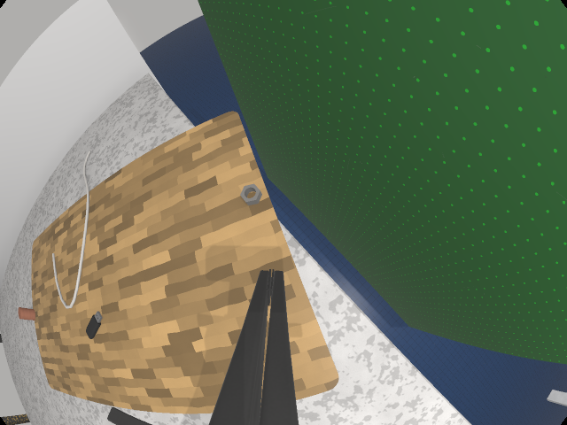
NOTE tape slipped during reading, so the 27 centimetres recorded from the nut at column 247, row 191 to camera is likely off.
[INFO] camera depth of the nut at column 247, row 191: 23.3 centimetres
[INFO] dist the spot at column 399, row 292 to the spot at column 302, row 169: 57.4 centimetres
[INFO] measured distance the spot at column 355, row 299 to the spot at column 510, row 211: 92.4 centimetres
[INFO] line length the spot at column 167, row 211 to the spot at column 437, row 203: 38.4 centimetres
